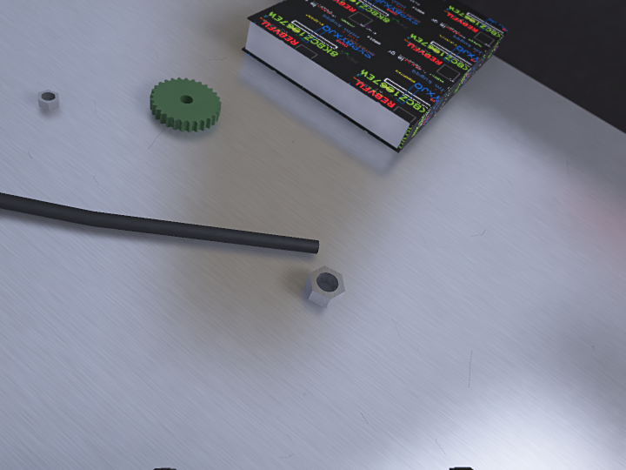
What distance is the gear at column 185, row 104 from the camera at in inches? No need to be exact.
~11 inches
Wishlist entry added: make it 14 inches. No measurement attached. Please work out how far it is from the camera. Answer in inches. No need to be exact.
~11 inches
